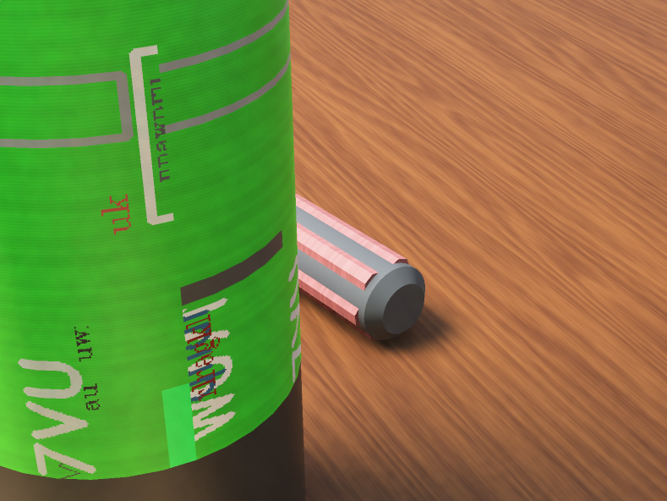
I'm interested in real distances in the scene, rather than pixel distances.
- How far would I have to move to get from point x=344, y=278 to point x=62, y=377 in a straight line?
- 11.3 centimeters
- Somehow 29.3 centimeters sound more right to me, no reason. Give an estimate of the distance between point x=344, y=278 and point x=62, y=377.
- 11.3 centimeters
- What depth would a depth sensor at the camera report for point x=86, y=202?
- 15.8 centimeters
